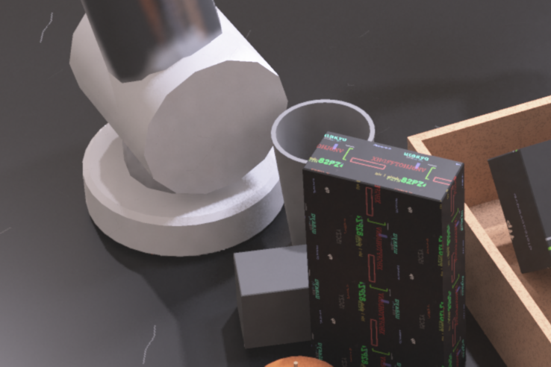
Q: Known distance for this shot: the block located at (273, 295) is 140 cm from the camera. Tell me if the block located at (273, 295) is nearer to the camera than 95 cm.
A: No
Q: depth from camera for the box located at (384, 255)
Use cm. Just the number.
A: 135
